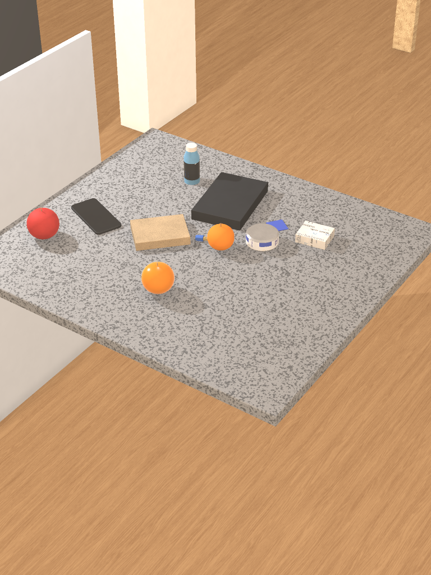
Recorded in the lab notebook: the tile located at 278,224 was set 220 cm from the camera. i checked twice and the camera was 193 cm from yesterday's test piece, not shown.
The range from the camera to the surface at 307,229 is 215 cm.
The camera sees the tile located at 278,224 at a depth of 220 cm.
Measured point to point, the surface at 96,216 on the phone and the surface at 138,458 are 70 cm apart.
